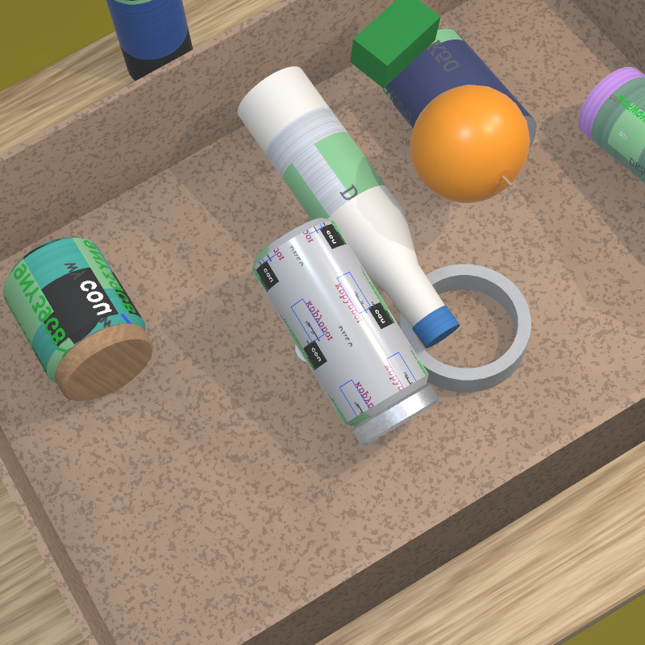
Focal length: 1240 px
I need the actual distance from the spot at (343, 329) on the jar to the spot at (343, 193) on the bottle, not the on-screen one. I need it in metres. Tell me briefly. Around 0.111 m.
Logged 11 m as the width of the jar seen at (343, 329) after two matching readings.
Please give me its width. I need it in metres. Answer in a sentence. Roughly 0.068 m. The 11 m figure must have the wrong number or unit.
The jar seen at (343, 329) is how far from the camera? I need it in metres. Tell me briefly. Estimated at 0.849 m.
